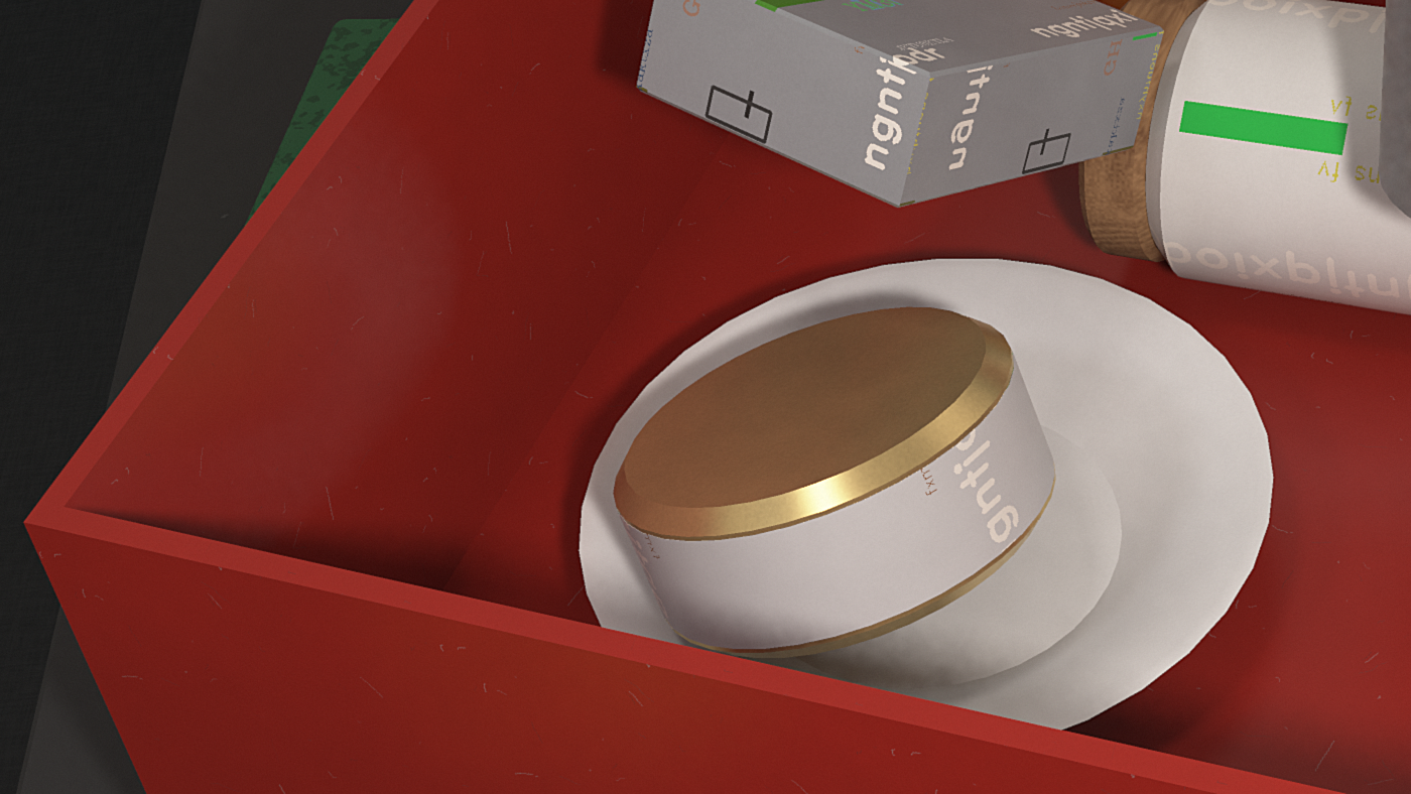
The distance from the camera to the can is 24.8 inches.
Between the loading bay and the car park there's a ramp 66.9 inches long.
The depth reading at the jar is 27.4 inches.
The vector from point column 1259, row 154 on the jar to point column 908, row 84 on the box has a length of 3.9 inches.
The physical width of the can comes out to 3.3 inches.
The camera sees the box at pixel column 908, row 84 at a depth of 25 inches.
